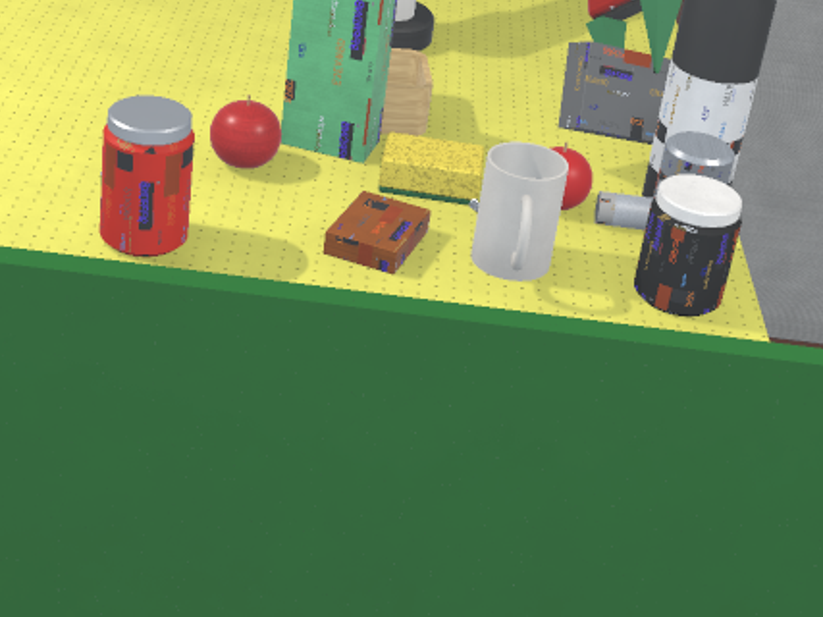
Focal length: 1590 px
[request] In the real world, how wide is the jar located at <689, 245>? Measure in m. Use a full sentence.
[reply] The true width of the jar located at <689, 245> is 0.08 meters.
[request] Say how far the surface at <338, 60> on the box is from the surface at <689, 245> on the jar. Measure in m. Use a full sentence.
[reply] Between the surface at <338, 60> on the box and the surface at <689, 245> on the jar, the distance is 0.41 meters.
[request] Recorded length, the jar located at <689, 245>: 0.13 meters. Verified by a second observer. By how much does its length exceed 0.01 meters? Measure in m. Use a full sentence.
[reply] It works out to 0.12 meters.
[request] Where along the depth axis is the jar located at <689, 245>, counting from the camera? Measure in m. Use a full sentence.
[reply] The jar located at <689, 245> has a depth from the camera of 1.44 meters.
